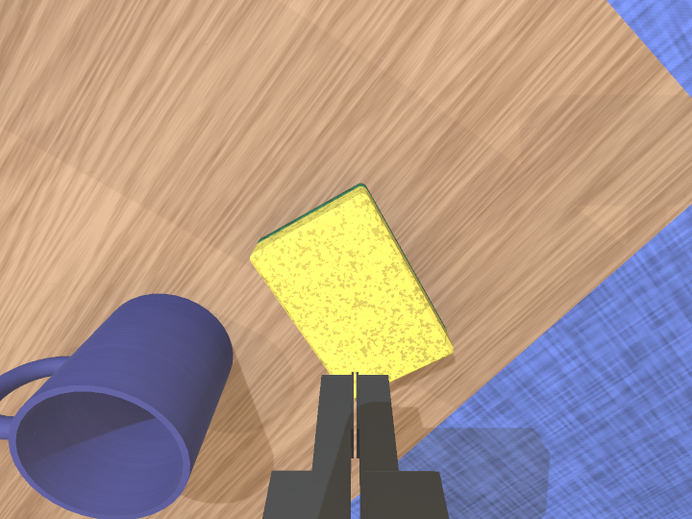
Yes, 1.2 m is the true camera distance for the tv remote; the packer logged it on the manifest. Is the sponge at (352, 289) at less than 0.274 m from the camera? Yep.
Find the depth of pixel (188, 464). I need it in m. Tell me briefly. Along the camera's viewing axis, pixel (188, 464) is 0.192 m out.
